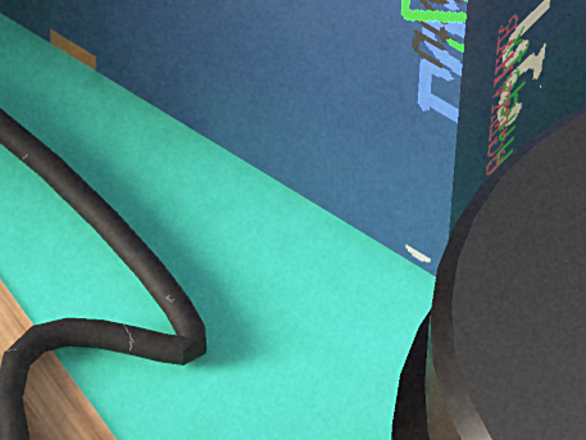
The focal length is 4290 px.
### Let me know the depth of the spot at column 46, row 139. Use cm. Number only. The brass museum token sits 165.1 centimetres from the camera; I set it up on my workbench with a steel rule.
57.4

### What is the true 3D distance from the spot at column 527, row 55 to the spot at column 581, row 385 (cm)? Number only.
13.4

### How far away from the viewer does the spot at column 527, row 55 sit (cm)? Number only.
54.2

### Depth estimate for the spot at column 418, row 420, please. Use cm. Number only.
43.2

